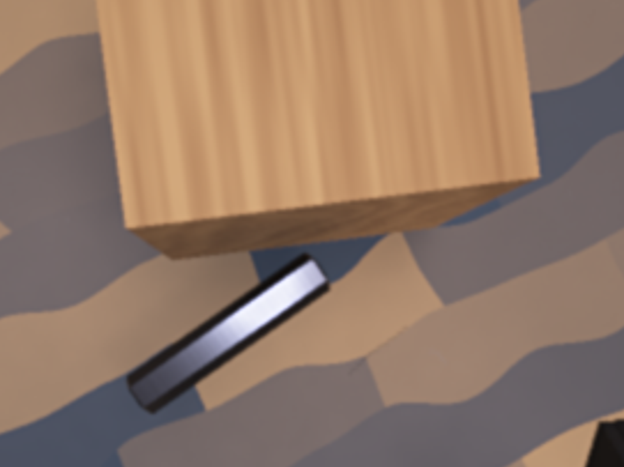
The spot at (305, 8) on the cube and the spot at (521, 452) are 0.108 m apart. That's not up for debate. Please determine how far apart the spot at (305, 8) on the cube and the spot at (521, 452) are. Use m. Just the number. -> 0.108
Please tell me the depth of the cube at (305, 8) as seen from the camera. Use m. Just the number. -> 0.103
